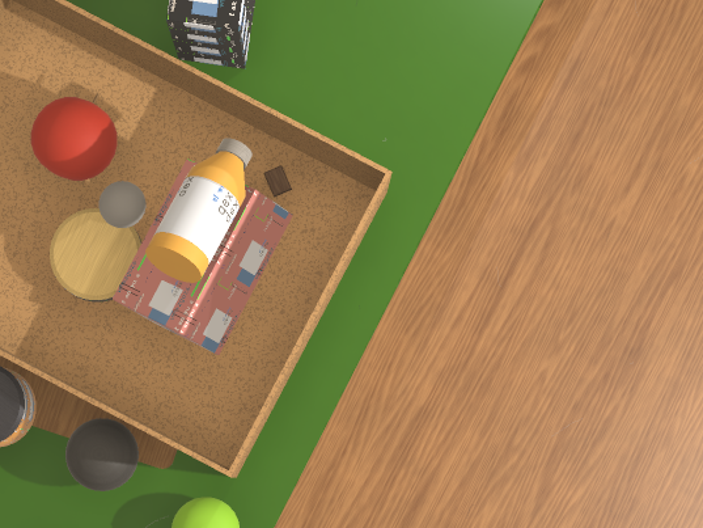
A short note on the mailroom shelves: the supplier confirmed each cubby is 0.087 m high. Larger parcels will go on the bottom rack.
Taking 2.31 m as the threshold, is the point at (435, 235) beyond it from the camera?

yes

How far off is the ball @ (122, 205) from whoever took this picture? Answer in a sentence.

The camera sees the ball @ (122, 205) at a depth of 2.49 m.

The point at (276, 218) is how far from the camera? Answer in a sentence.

The z-distance from the camera to the point at (276, 218) is 2.5 m.

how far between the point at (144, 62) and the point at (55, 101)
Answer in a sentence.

The Euclidean distance from the point at (144, 62) to the point at (55, 101) measures 0.09 m.

